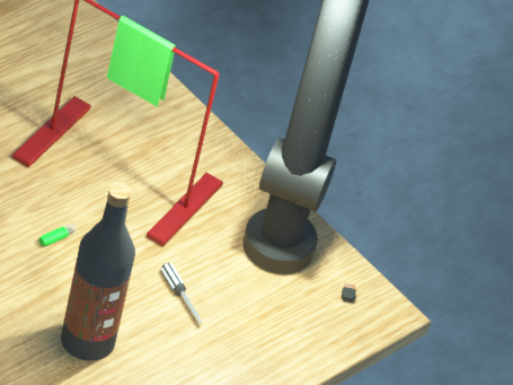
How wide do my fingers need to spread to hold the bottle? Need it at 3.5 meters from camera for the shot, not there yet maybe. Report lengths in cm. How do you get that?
Distance from the camera: about 451.7 cm
Edge pixels: (76, 265), (130, 277)
Apparent size = sqrt((130 - 76)^2 + (277 - 265)^2) = 55 px
Focal length: about 3360 px
Actual size = distance from the camera * apparent size / focal length = 451.7 * 55 / 3360 = 7.4 cm
